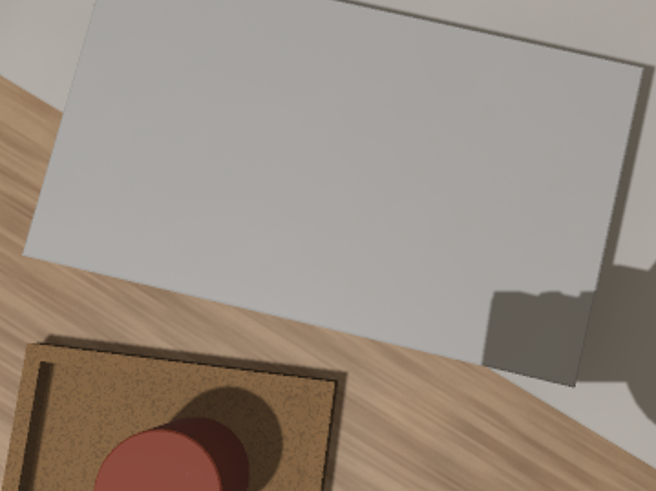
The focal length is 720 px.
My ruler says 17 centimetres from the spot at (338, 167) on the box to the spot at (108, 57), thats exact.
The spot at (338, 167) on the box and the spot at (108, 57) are 17 centimetres apart.
